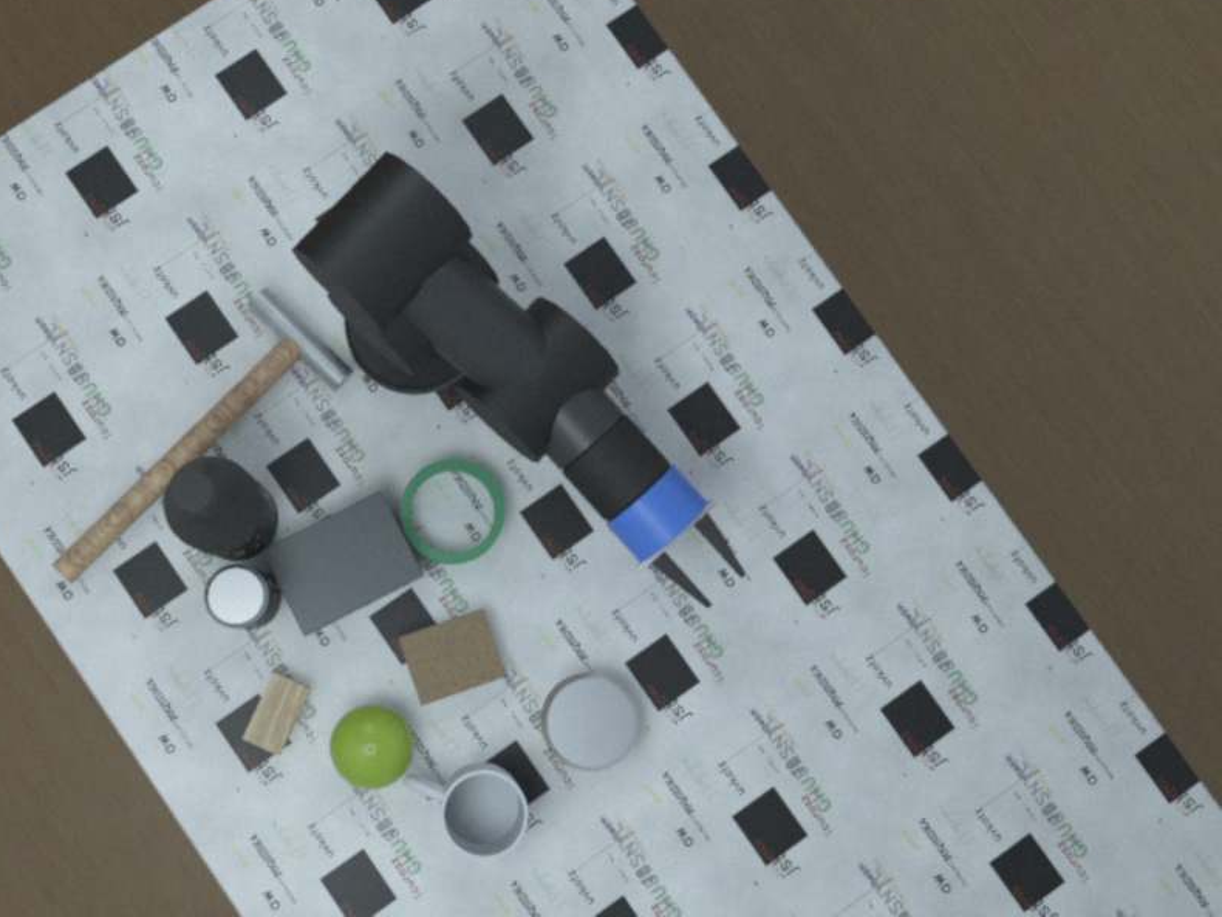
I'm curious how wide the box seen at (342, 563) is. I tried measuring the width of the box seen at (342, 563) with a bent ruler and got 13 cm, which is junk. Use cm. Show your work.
Distance from the camera ≈ 151.2 cm
Edge pixels: (283, 593), (402, 534)
Apparent size = √((402 - 283)² + (593 - 534)²) = 133 px
Focal length ≈ 1730 px
Real size = distance from the camera · apparent size / focal length = 151.2 · 133 / 1730 = 11.6 cm
